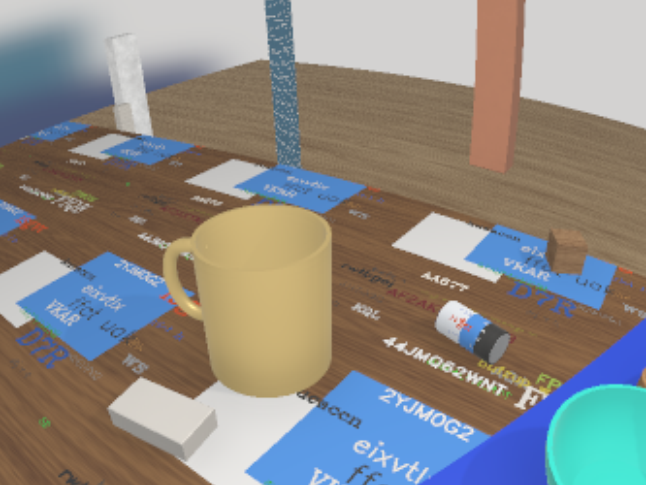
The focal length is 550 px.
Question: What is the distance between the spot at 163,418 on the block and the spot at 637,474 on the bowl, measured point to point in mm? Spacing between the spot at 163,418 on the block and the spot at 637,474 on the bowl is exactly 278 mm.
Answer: 278

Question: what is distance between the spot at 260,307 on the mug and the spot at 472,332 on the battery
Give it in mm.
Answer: 147

